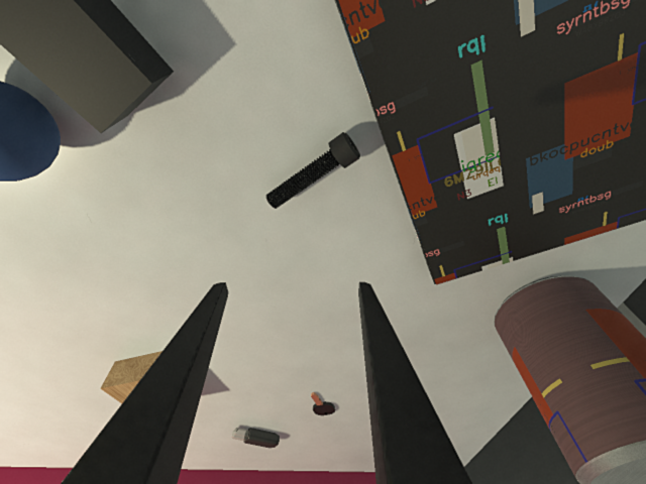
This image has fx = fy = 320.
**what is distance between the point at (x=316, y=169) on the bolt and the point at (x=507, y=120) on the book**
about 9.3 cm

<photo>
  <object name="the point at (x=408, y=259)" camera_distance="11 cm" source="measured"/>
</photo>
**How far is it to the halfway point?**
5.5 cm

